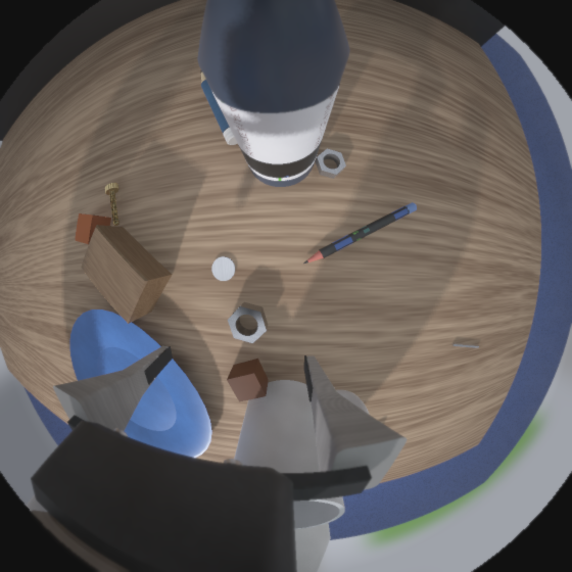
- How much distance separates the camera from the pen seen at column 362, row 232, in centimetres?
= 14.4
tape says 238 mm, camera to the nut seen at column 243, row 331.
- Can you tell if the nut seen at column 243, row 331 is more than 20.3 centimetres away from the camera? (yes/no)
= Yes.
